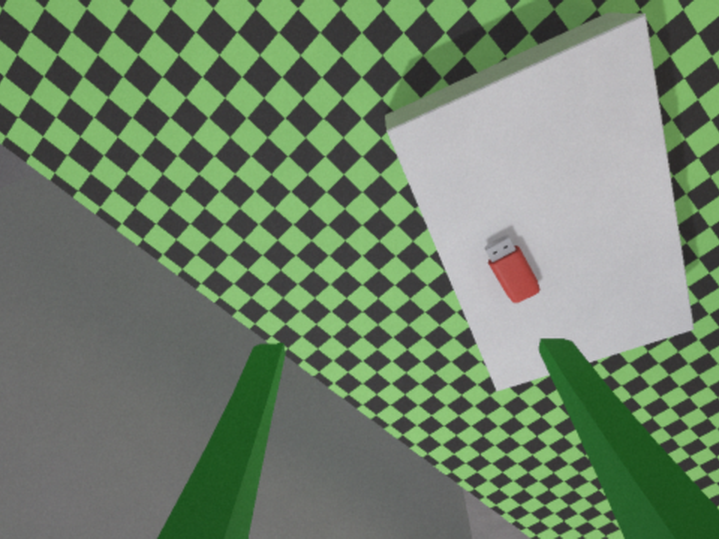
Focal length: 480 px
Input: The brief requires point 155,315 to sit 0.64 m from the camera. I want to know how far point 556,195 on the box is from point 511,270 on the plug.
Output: 0.045 m
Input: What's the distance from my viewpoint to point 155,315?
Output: 0.727 m
